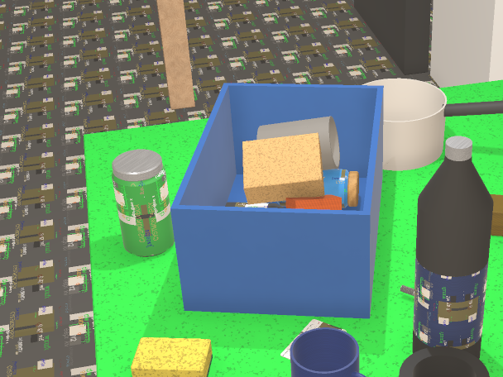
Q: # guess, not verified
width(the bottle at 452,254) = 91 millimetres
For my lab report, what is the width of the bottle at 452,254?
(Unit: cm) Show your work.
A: Depth ≈ 111.9 cm
Endpoints: (416, 242), (489, 248)
Span in pixels = √((489 − 416)² + (248 − 242)²) = 73 px
Focal length ≈ 950 px
Real span = depth × span in pixels ÷ focal length = 111.9 × 73 ÷ 950 = 8.6 cm
